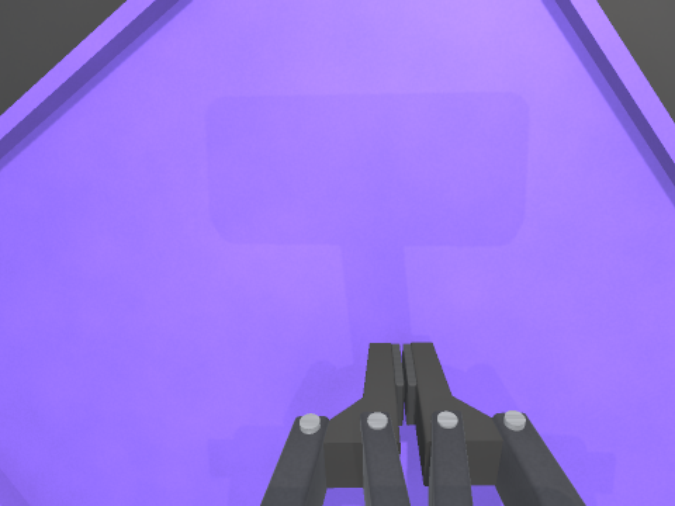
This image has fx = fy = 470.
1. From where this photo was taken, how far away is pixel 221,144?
Looks like 14 centimetres.
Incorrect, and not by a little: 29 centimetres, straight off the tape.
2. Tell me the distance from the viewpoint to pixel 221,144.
Using the given value, 29 centimetres.
